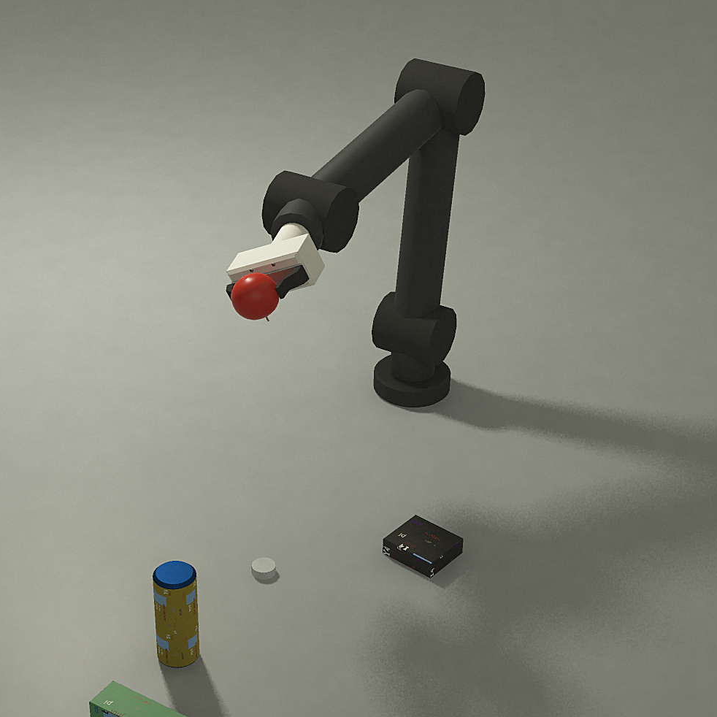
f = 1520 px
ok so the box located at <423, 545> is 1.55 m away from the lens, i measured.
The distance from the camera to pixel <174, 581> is 1.37 m.
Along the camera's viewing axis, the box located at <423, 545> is 1.55 m out.
